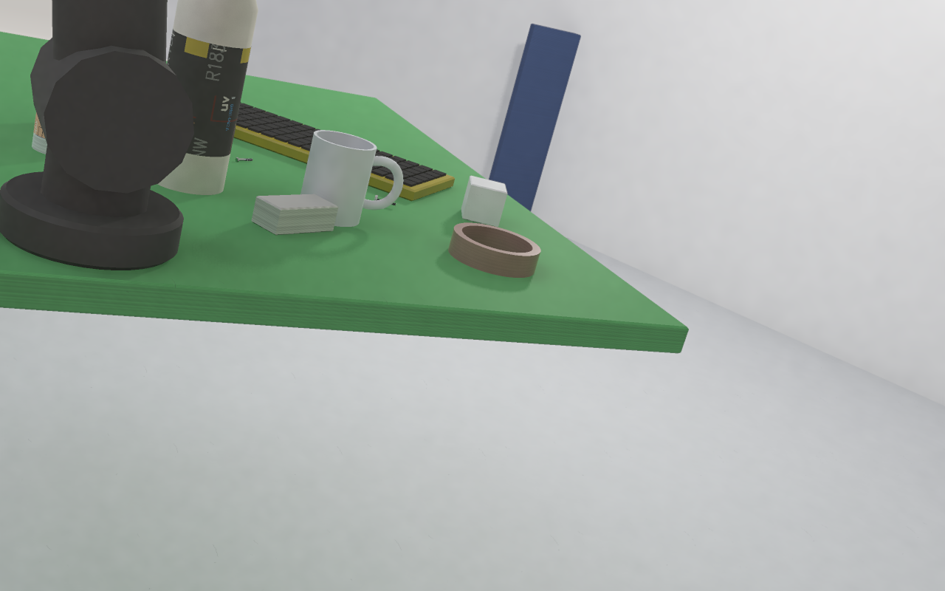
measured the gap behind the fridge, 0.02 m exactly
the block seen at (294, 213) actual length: 0.084 m
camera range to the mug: 1.124 m
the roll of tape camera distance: 1.121 m
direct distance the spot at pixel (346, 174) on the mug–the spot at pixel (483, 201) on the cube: 0.215 m
